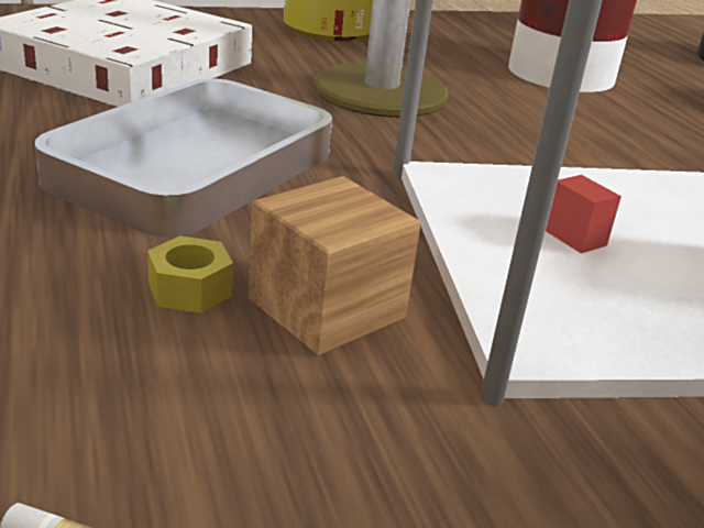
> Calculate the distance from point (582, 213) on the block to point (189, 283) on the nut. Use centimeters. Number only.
19
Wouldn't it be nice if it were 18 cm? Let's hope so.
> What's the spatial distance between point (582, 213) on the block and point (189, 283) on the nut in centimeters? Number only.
19
